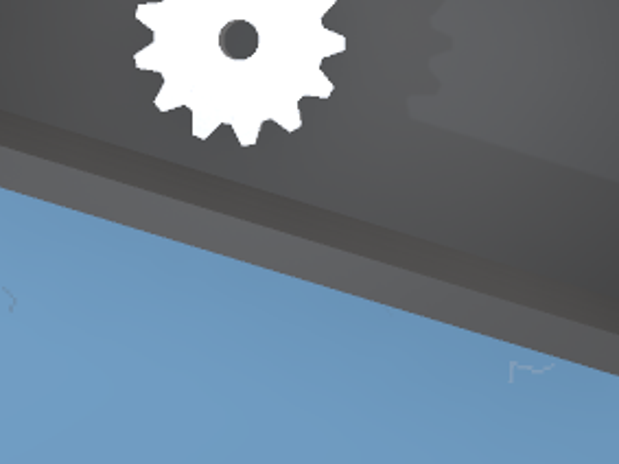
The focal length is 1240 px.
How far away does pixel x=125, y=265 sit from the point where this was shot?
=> 248 mm
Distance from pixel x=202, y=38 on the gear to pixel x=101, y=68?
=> 25 mm
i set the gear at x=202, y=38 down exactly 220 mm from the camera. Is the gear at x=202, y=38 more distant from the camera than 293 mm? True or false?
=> False
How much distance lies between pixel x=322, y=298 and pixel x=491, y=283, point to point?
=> 45 mm
